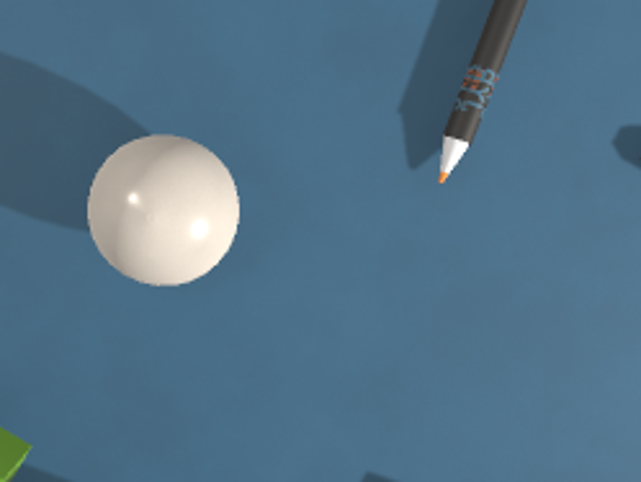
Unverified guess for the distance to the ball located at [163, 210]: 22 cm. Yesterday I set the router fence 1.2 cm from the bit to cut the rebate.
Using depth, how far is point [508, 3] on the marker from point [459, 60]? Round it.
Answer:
3 cm
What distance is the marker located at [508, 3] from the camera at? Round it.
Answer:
30 cm
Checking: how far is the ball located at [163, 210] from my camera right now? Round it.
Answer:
26 cm
